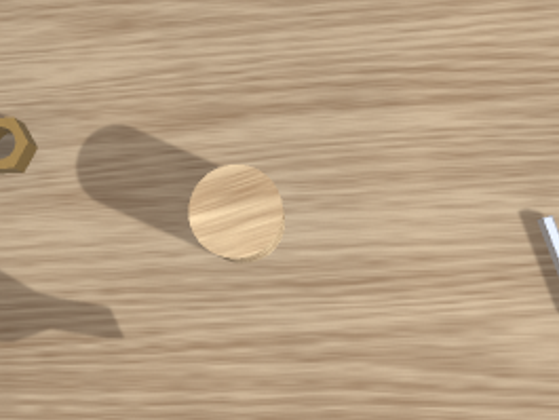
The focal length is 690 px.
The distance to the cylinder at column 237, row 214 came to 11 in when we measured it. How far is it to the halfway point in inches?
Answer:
5.5 in
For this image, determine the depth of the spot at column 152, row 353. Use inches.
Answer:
12.2 in
